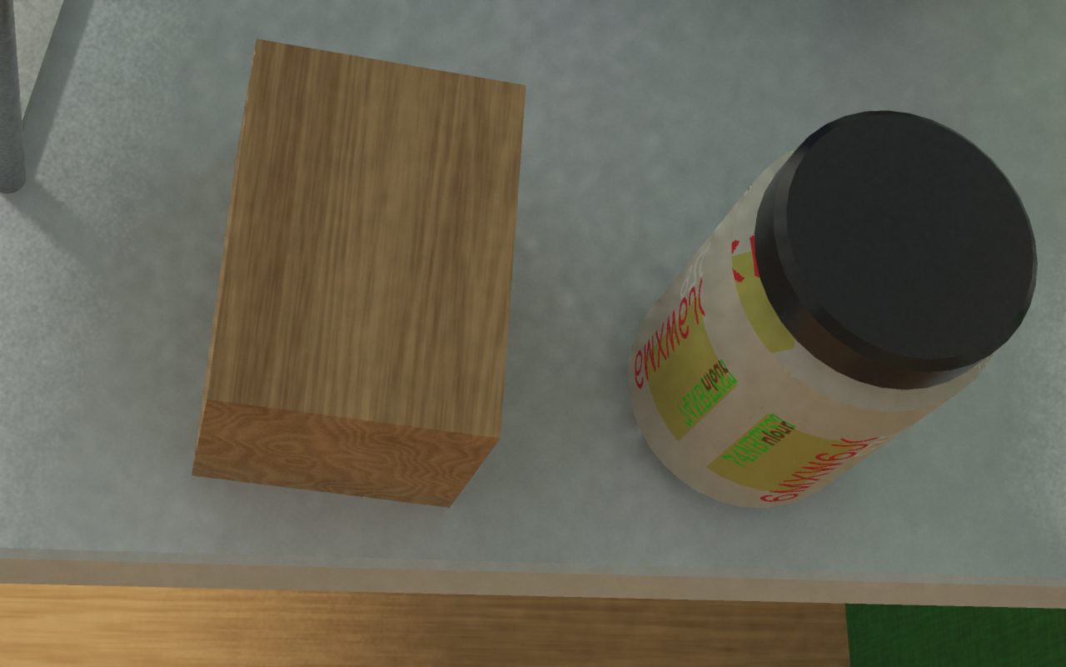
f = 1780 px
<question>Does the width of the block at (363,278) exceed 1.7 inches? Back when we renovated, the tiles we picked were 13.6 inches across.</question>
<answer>Yep</answer>
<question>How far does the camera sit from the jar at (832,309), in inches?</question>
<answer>Roughly 13.6 inches</answer>
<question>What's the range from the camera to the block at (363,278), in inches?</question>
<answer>Roughly 14.8 inches</answer>
